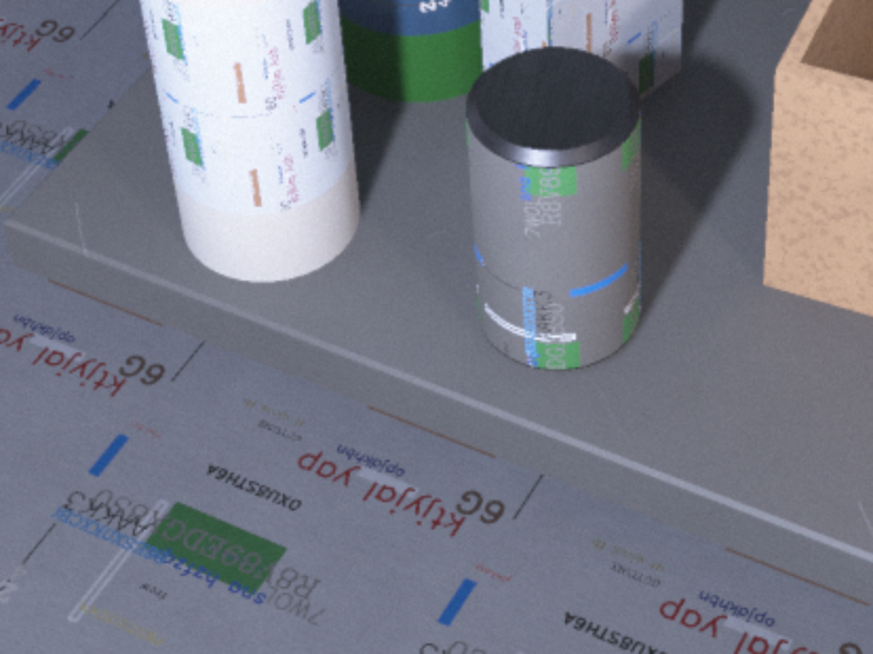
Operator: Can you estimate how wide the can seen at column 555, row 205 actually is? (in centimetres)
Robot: The can seen at column 555, row 205: about 6.4 centimeters.
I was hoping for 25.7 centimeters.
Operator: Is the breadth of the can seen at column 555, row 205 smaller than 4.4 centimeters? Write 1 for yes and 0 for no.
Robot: 0
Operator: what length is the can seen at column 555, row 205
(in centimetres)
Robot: close to 13.2 centimeters
